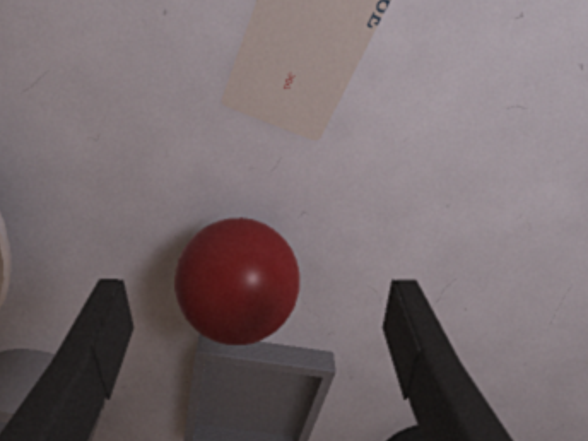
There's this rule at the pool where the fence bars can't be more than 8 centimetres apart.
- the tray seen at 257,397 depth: 34.2 centimetres
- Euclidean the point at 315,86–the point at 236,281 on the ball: 10 centimetres
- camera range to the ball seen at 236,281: 20 centimetres
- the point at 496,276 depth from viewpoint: 28.1 centimetres
